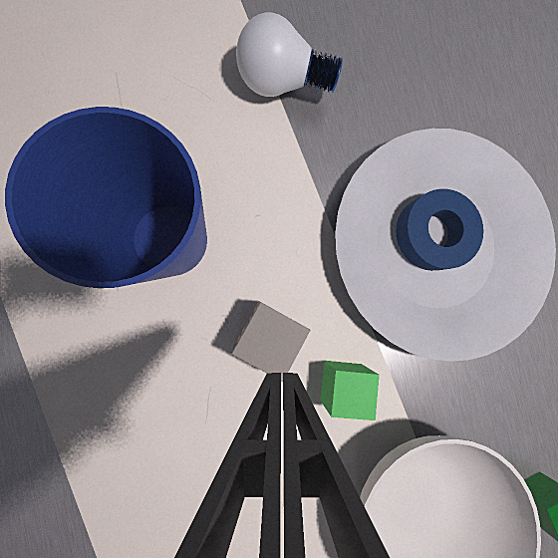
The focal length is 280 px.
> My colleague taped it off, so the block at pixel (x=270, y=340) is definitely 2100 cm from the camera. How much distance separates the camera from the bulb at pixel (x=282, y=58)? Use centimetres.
Approximately 20.7 cm.
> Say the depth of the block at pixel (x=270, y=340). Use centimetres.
2100 cm can't be right. It looks like about 19.7 cm.
